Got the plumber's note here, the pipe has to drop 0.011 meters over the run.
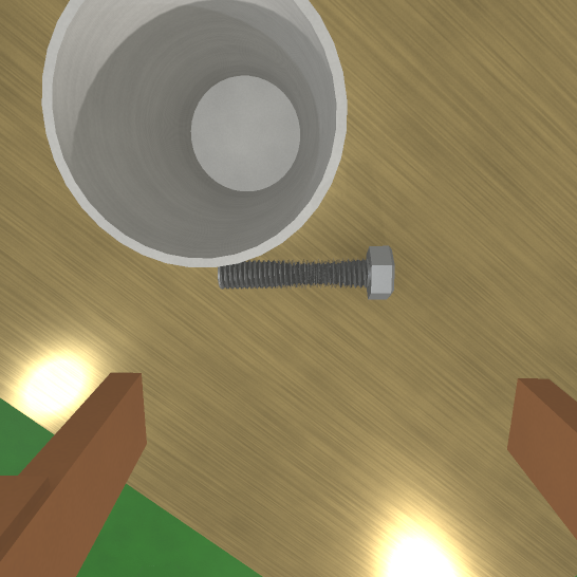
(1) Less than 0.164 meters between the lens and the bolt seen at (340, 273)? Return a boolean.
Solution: False
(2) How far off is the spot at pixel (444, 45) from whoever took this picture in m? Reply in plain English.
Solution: Relative to the camera, the spot at pixel (444, 45) sits at a depth of 0.221 meters.
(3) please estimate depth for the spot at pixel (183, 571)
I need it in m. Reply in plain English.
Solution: The spot at pixel (183, 571) sits 0.319 meters from the camera.
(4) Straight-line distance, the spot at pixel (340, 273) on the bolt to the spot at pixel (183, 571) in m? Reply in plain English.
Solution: The vector from the spot at pixel (340, 273) on the bolt to the spot at pixel (183, 571) has a length of 0.242 meters.
